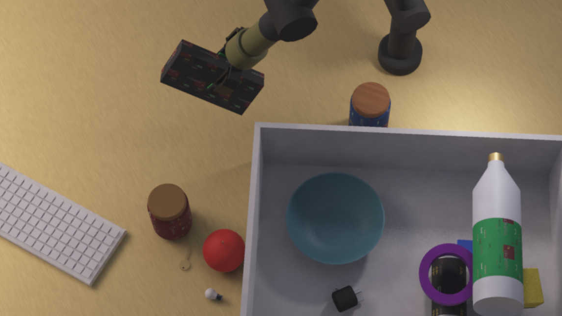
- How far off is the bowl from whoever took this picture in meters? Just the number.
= 2.28
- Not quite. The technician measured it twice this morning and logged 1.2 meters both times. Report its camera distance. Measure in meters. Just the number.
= 1.2
